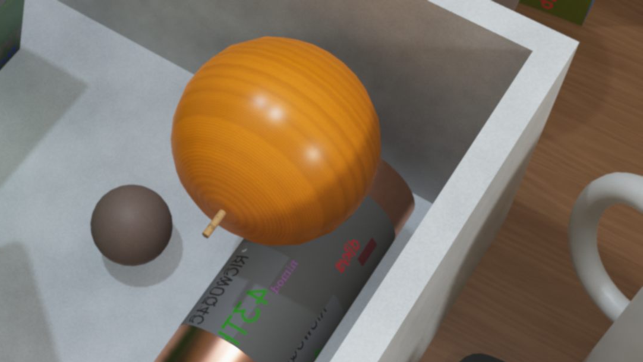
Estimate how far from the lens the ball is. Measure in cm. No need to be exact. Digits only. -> 37
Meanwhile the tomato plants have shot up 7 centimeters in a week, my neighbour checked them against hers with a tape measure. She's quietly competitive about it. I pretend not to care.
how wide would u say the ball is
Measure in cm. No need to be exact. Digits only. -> 3
